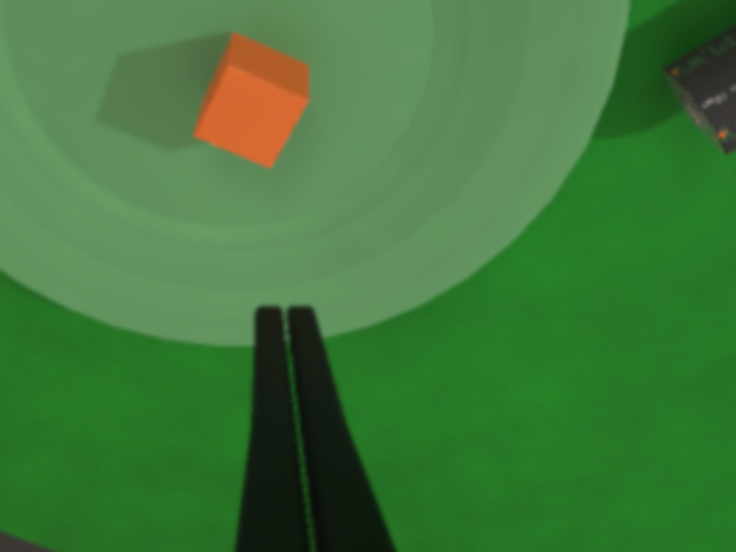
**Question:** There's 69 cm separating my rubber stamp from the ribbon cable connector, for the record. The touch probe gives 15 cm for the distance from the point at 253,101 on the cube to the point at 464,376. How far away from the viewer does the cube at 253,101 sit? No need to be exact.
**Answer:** 17 cm.

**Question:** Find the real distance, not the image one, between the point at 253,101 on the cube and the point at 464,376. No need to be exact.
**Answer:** 15 cm.

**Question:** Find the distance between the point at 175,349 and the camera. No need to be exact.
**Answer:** 26 cm.

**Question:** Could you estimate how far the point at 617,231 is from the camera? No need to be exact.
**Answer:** 24 cm.

